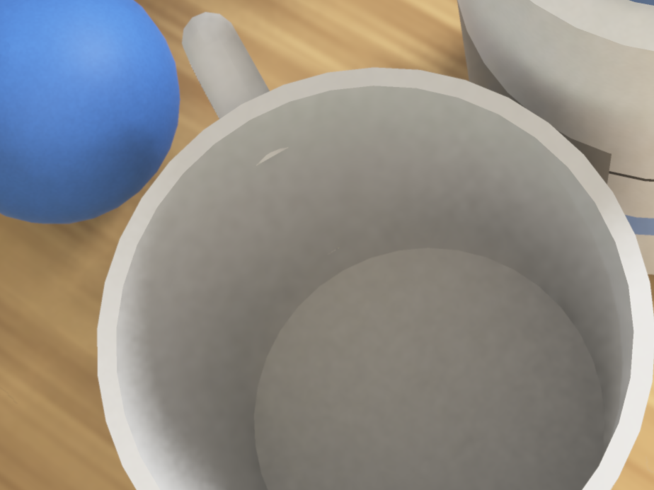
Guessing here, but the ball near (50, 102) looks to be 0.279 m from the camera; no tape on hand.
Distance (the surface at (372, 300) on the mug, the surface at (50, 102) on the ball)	0.084 m
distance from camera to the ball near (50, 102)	0.272 m
